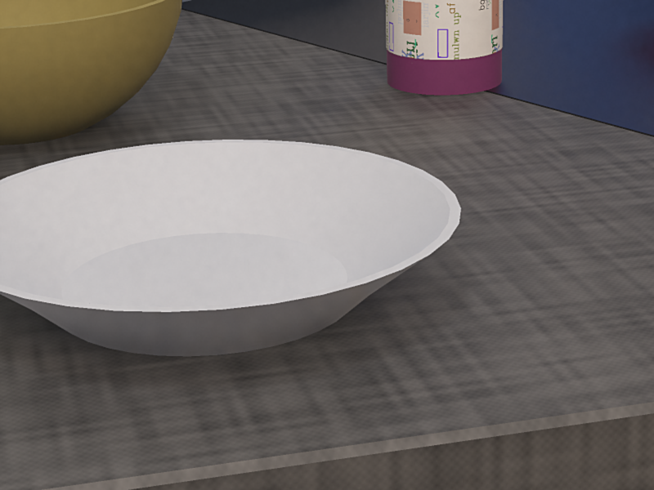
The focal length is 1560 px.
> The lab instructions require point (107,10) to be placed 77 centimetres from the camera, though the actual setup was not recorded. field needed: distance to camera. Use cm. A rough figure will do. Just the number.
66
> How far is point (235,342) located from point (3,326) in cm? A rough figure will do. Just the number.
7
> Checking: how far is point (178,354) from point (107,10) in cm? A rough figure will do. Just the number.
29
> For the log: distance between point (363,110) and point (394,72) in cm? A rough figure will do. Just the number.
4
